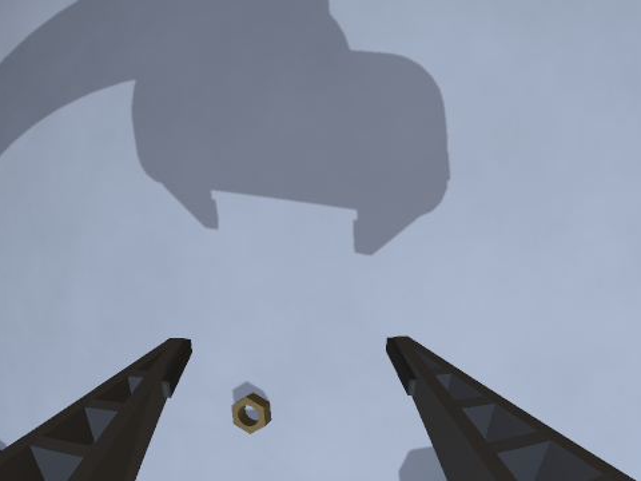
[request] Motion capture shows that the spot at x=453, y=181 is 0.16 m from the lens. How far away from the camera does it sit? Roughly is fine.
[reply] 0.16 m
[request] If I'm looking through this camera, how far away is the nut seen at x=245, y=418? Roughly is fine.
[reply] roughly 0.17 m
